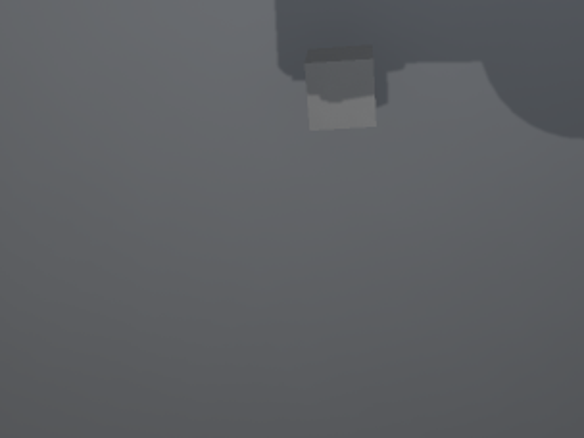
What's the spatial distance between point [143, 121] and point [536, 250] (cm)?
20.4

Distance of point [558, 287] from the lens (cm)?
41.9

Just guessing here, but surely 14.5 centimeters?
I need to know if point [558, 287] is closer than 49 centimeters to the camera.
Yes.

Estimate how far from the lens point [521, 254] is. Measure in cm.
41.4

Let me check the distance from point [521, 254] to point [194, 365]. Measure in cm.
18.5

